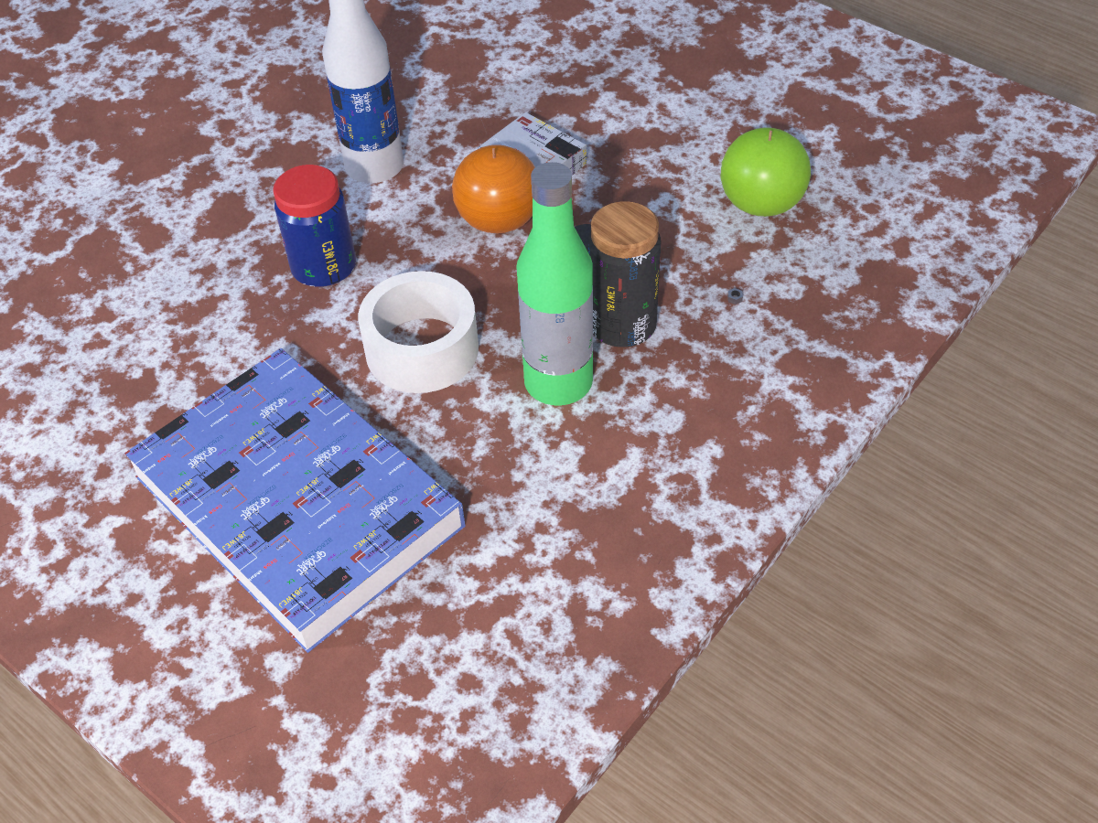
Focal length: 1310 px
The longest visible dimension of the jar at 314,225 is 11.1cm.
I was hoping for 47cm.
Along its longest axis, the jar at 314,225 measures 11.1cm.
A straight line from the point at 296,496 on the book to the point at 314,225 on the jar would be 26.1cm long.
